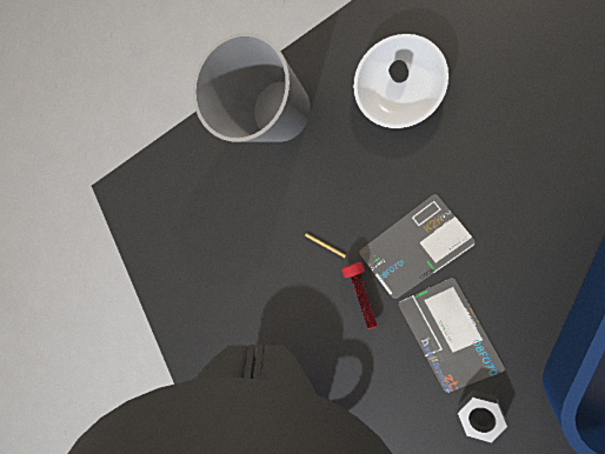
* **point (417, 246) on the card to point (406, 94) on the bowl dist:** 0.132 metres.
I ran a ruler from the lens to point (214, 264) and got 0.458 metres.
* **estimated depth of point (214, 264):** 0.458 metres.
